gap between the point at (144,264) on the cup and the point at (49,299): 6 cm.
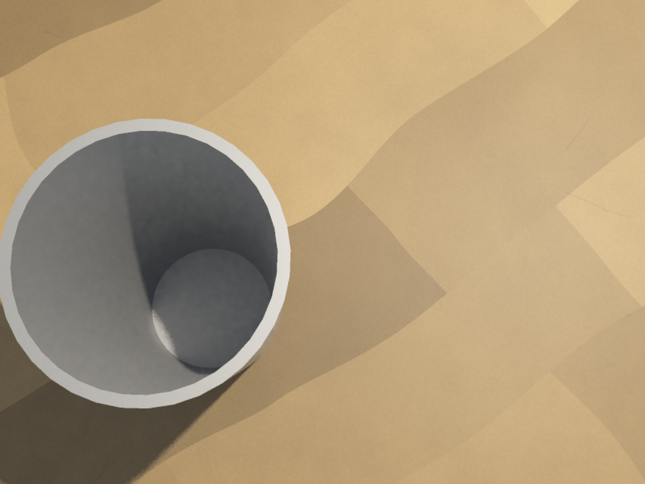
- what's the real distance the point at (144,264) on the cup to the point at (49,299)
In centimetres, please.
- 6 cm
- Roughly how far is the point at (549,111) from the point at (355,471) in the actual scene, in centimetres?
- 13 cm
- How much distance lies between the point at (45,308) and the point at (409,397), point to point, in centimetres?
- 12 cm
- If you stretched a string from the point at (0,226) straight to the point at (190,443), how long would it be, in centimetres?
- 9 cm
